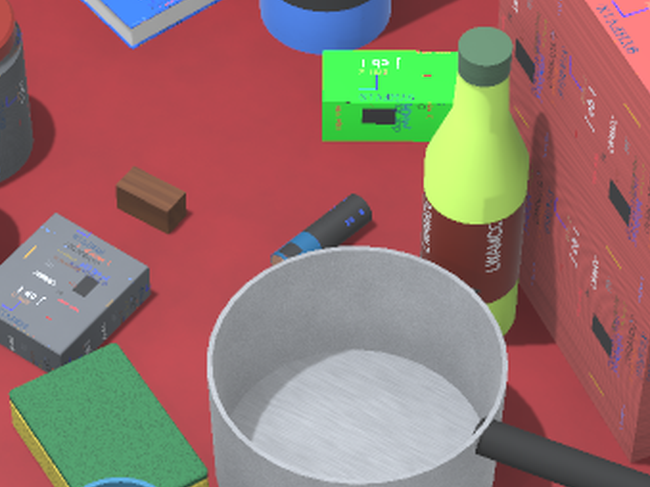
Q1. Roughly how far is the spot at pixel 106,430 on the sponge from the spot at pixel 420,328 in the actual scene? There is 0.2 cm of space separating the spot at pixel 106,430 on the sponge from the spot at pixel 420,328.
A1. Roughly 20 cm. The 0.2 cm figure must have the wrong number or unit.

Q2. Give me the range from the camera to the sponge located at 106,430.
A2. About 166 cm

